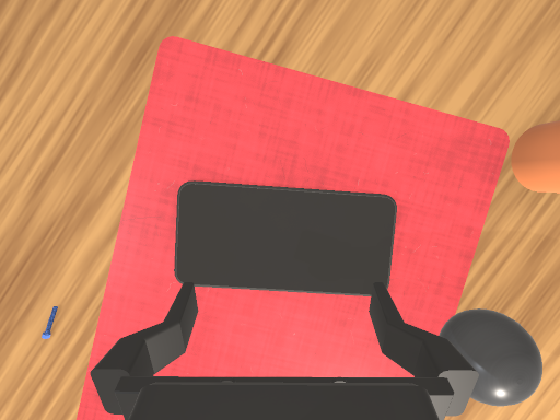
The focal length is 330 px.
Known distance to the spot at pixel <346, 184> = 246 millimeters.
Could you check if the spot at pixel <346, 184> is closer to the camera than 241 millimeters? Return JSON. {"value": false}
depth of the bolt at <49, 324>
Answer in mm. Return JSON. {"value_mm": 245}
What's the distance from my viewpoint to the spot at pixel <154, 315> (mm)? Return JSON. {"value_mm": 251}
